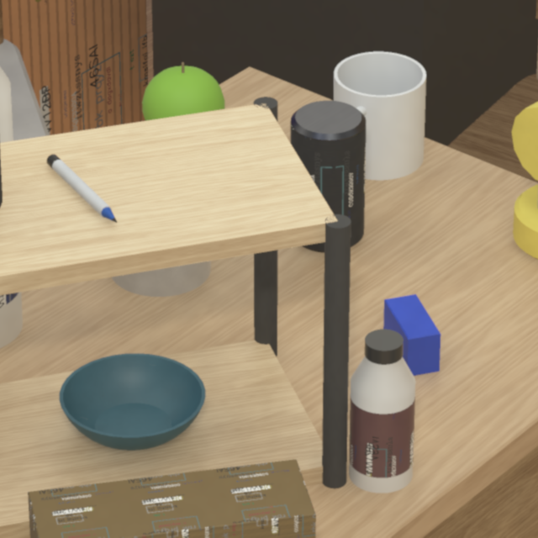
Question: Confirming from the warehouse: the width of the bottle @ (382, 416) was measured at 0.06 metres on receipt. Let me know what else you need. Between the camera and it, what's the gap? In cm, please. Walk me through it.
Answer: Physical size ≈ 6.0 cm (your figure)
Opposite edges: (349, 410), (413, 412)
Apparent size = √((413 - 349)² + (412 - 410)²) = 64 px
Focal length ≈ 3140 px
Distance from the camera = focal length · physical size / apparent size = 3140 · 6.0 / 64 = 294.4 cm
